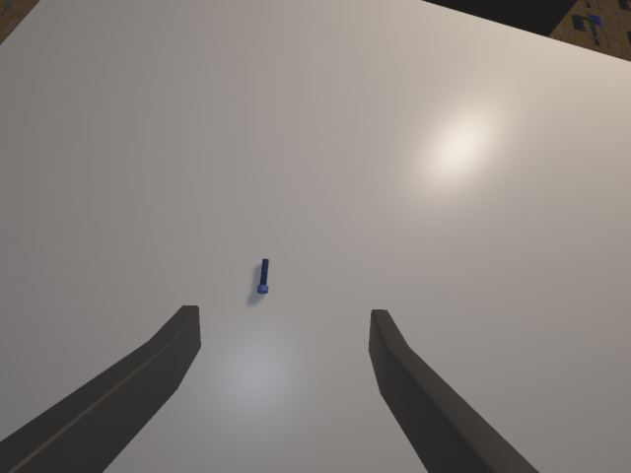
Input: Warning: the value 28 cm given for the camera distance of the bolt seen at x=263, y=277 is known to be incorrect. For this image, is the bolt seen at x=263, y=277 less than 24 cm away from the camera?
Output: yes
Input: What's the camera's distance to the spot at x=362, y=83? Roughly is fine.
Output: 29 cm
